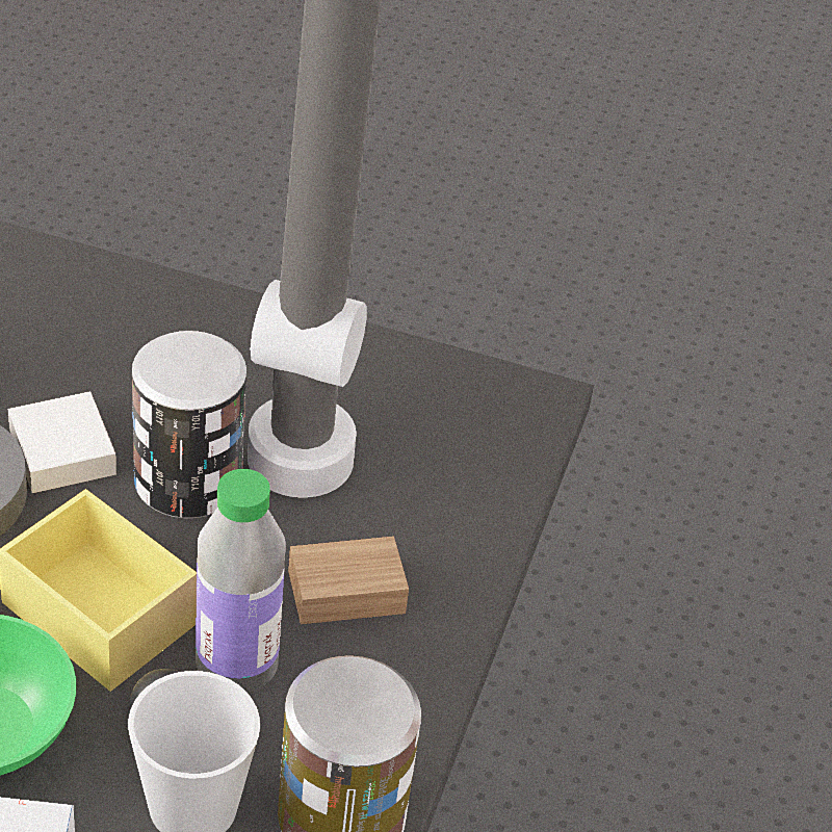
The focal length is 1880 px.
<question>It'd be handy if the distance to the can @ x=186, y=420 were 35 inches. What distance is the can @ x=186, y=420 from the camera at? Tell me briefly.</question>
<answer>Maybe 47 inches.</answer>
